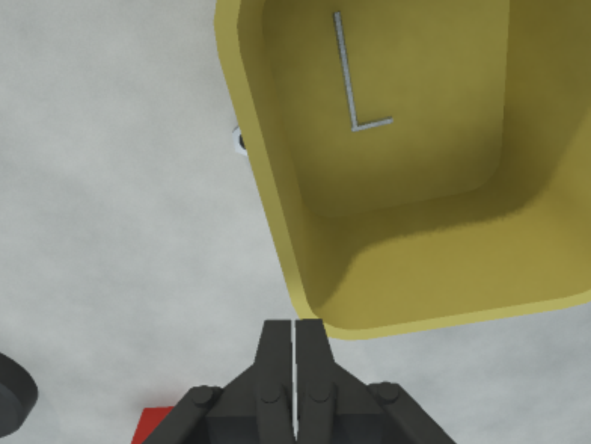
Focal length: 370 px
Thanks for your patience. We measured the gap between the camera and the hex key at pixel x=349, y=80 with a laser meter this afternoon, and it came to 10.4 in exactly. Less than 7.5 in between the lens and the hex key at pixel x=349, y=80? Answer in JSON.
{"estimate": false}
